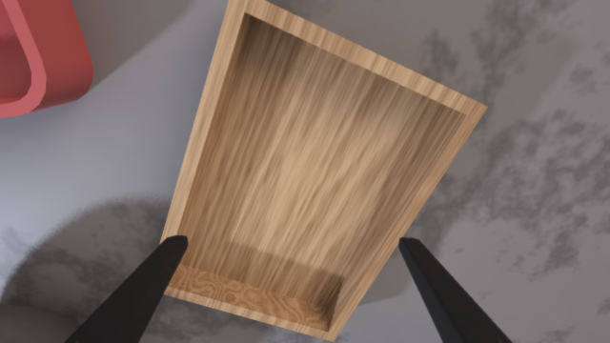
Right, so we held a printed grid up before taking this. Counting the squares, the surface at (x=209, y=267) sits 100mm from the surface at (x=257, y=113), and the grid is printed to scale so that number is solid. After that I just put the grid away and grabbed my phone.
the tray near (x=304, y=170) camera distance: 157mm
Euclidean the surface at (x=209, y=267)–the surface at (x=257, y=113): 100mm
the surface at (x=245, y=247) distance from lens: 176mm
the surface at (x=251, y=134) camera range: 149mm
